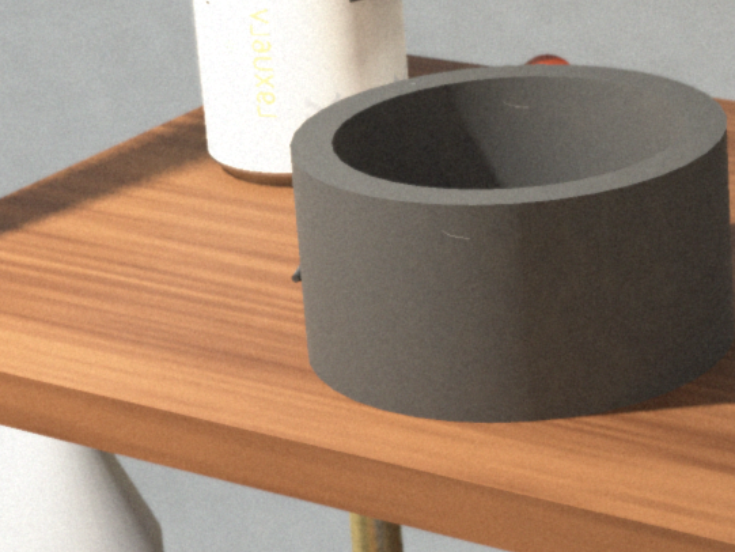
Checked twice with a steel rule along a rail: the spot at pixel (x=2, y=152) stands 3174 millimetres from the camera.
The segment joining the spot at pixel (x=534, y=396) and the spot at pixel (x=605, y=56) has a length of 2862 millimetres.
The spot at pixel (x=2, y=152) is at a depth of 3174 millimetres.
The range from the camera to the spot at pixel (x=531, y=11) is 3503 millimetres.
